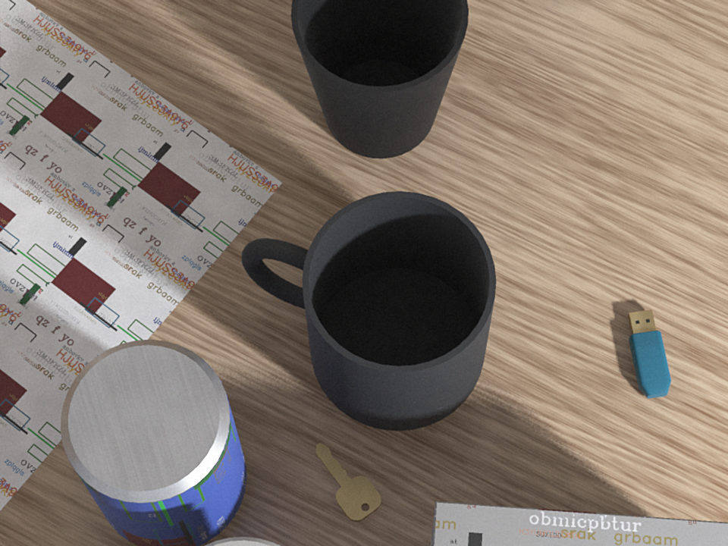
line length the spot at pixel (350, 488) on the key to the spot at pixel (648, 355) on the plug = 6.4 inches
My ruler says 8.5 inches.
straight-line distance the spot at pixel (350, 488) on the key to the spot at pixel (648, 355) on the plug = 8.5 inches
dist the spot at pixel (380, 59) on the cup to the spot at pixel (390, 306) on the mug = 7.4 inches
